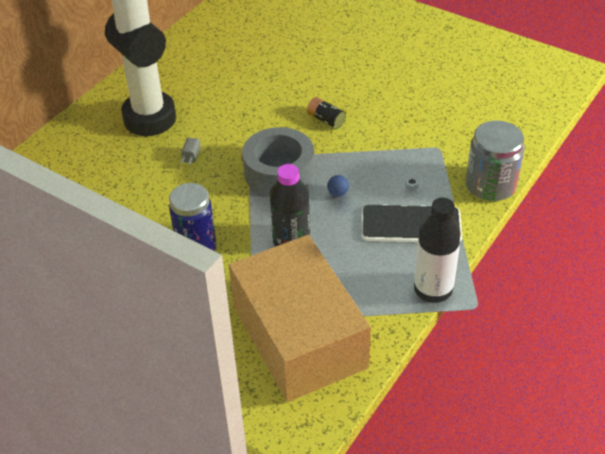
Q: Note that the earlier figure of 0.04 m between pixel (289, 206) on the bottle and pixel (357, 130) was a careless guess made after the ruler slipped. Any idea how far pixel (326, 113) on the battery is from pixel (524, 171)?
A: approximately 0.34 m
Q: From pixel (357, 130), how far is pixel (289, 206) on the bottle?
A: approximately 0.32 m
